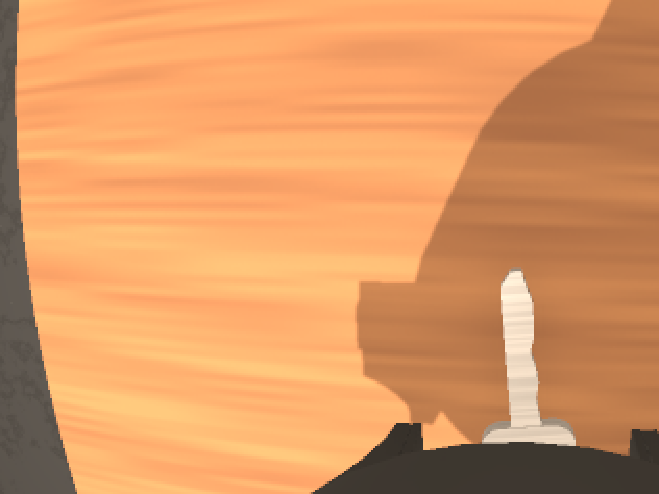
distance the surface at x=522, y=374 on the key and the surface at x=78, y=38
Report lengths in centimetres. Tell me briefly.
Just about 12.5 cm.
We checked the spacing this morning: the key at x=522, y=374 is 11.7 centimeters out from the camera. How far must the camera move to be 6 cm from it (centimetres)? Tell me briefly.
That comes to 5.7 cm.
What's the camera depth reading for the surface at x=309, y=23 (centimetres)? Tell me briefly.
11.9 cm.
